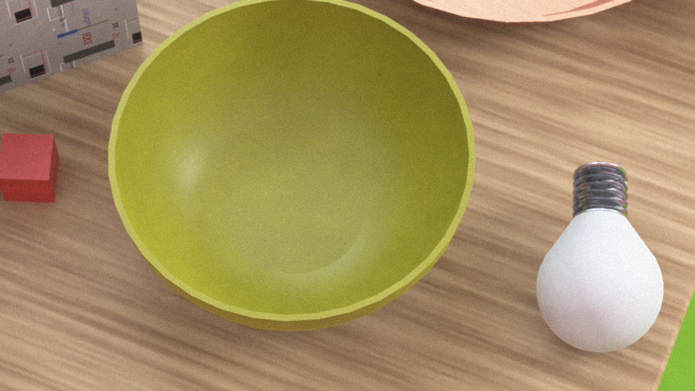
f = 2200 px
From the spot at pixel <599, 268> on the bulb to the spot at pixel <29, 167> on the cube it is 273 millimetres.
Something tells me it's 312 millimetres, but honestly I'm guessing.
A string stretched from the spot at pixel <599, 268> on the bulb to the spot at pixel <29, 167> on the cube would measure 273 millimetres.
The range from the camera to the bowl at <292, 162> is 1063 millimetres.
